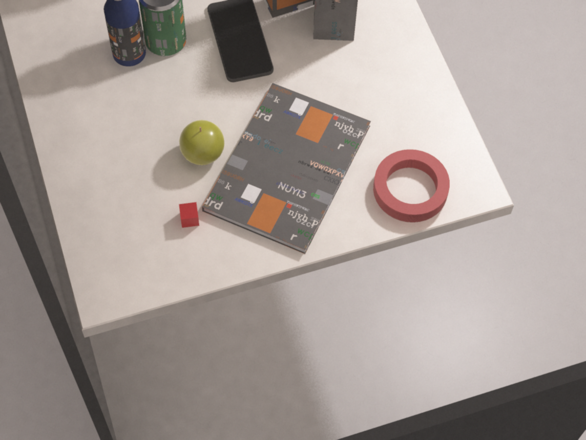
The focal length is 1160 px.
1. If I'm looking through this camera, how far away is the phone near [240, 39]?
1.84 m
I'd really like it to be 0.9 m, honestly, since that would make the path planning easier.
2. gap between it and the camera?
1.84 m
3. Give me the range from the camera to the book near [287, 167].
1.73 m
